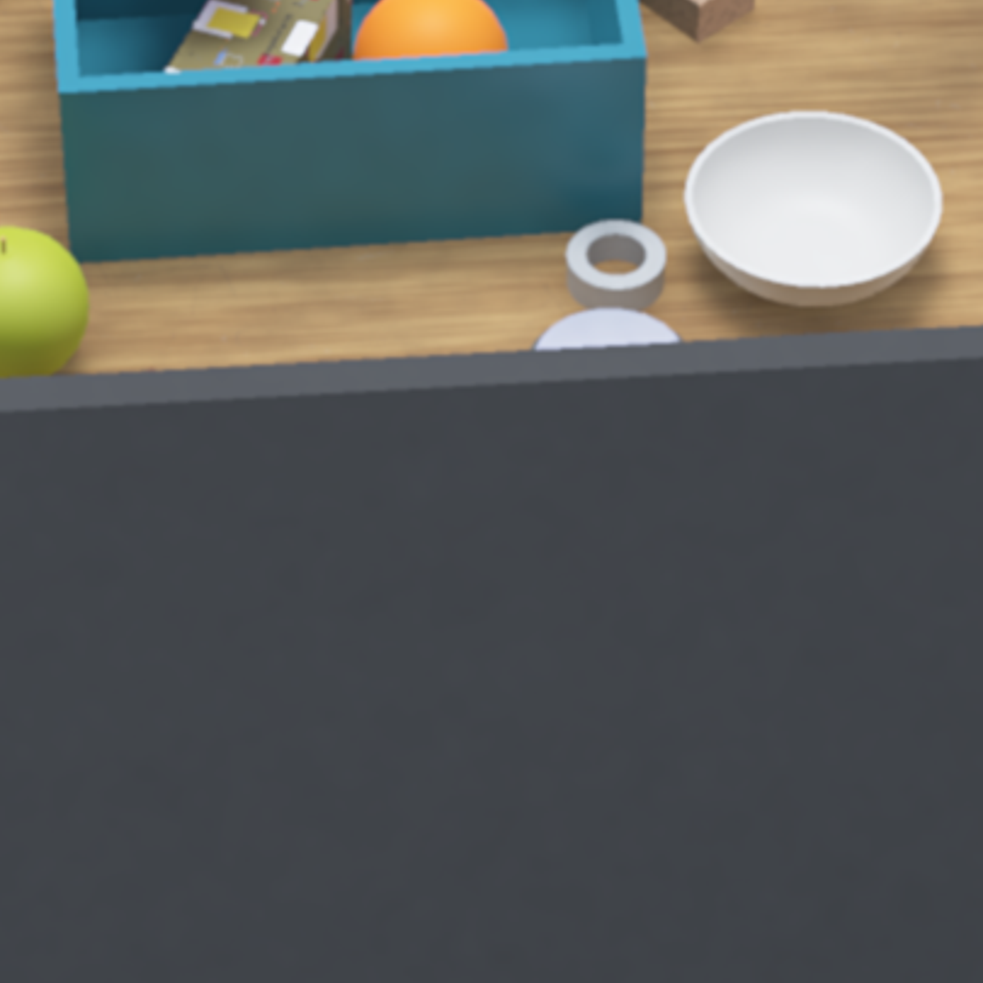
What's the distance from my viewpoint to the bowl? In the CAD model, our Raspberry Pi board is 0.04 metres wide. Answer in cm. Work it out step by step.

Physical size ≈ 13.1 cm
Edges: (688, 208), (940, 208)
Apparent size = 940 - 688 = 252 px
Focal length ≈ 5720 px
Distance = focal length · physical size / apparent size = 5720 · 13.1 / 252 = 297.3 cm
